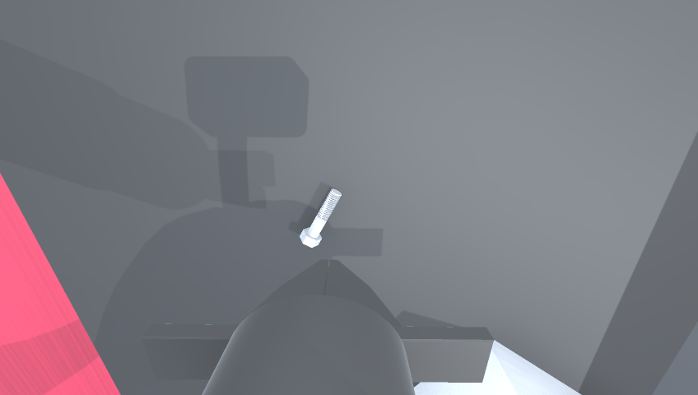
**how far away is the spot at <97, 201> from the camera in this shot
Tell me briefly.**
0.176 meters from the camera.

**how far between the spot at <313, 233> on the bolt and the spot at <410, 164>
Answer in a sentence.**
It comes to 0.079 meters.

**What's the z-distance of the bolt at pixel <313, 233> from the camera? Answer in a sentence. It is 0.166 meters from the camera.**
That's 0.166 meters.

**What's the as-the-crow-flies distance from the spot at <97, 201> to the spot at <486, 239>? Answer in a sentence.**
It comes to 0.264 meters.

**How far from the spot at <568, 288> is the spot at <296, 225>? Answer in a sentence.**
I get 0.209 meters.

